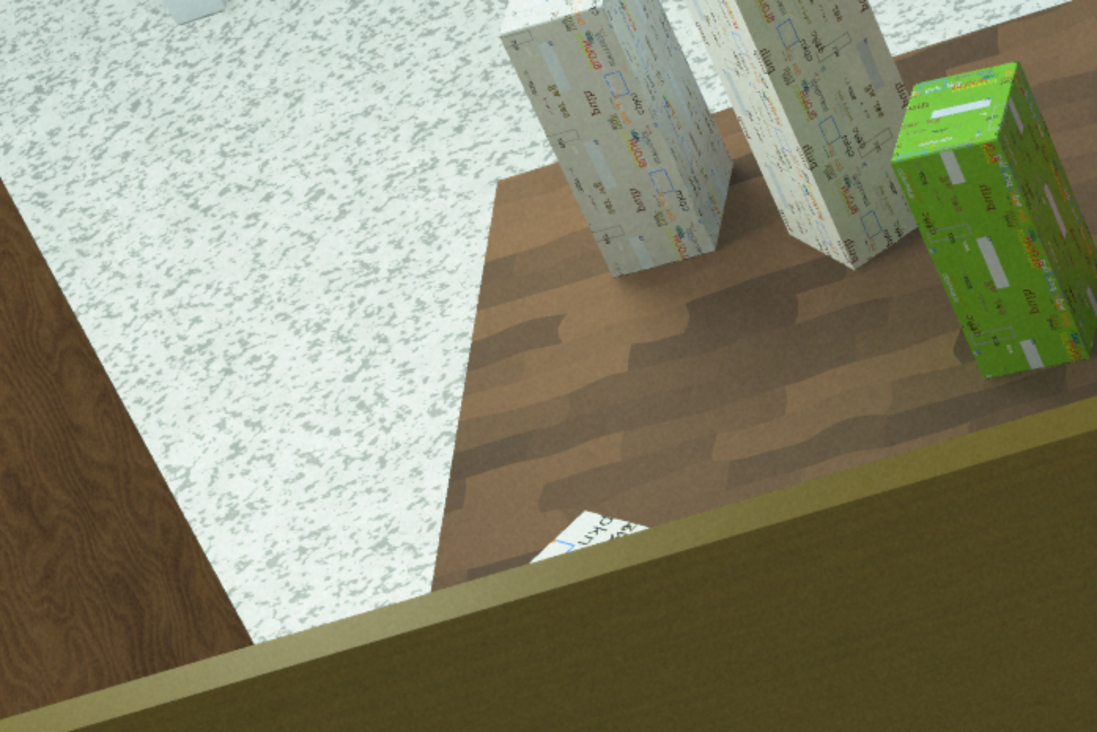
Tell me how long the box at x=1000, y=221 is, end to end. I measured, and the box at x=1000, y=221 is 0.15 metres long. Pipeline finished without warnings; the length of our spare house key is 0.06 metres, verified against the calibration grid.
0.15 metres
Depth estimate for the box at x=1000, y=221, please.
2.28 metres
